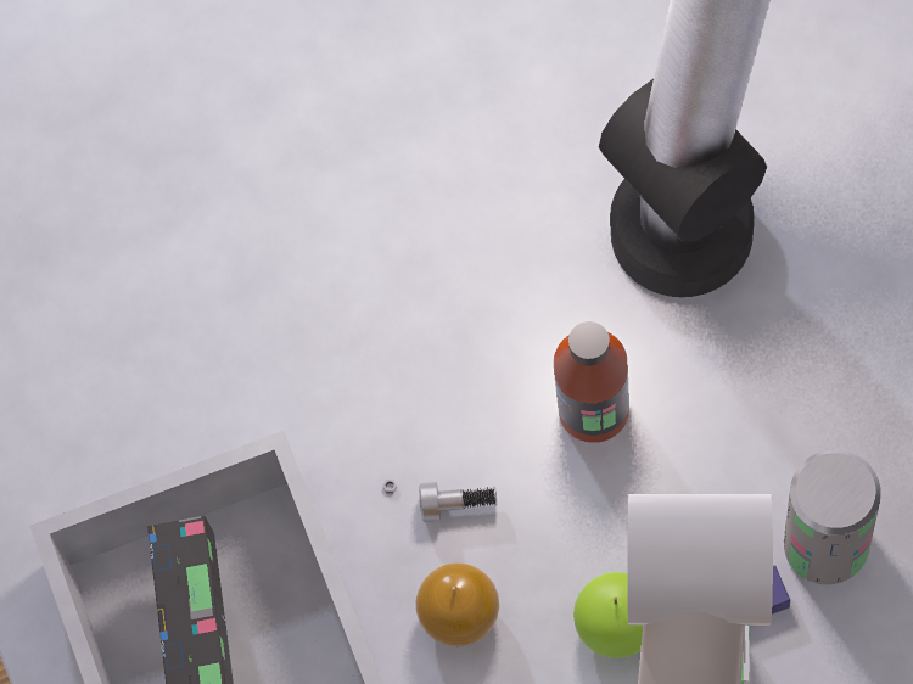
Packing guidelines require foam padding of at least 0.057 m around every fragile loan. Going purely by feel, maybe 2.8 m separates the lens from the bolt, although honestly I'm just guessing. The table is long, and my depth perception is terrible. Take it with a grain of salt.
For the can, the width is 0.06 m.
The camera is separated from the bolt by 1.98 m.
